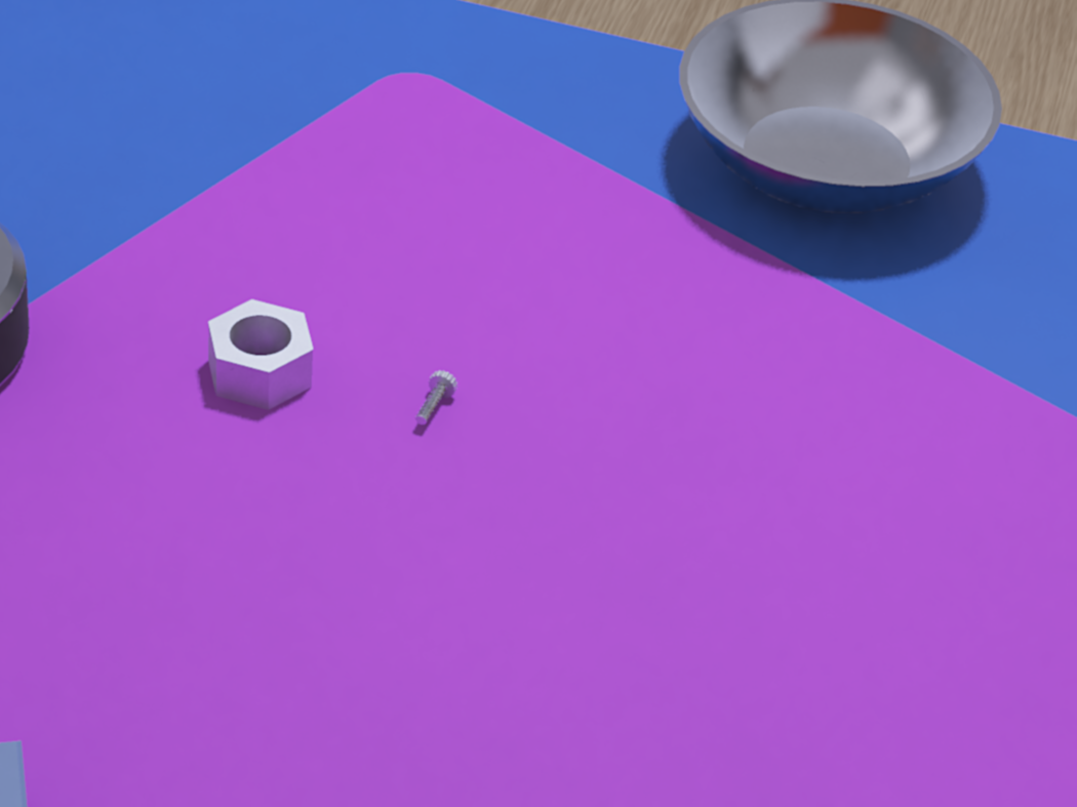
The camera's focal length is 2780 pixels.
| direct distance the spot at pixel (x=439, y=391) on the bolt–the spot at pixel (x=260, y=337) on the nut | 6.4 centimeters. |
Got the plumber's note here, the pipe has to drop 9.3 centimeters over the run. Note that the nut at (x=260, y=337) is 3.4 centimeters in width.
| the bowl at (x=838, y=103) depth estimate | 105.2 centimeters. |
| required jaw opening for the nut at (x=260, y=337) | 3.4 centimeters. |
